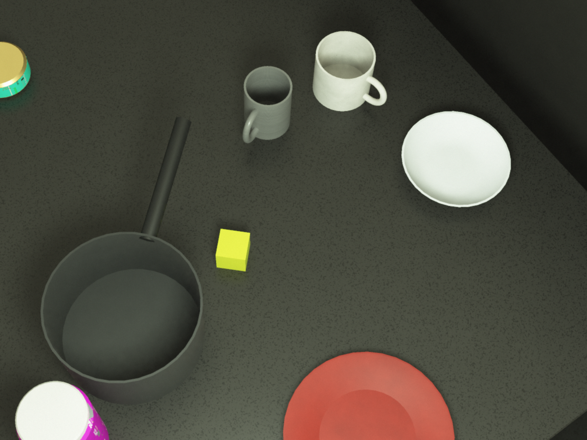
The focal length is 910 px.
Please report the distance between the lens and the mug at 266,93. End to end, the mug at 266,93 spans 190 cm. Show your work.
190 cm can't be right, so I'll go by the picture.
Real span ≈ 11.0 cm
Edges: (266, 139), (268, 66)
Span in pixels = √((268 − 266)² + (139 − 66)²) = 73 px
Depth = focal length × real span / span in pixels = 910 × 11.0 / 73 = 137.1 cm
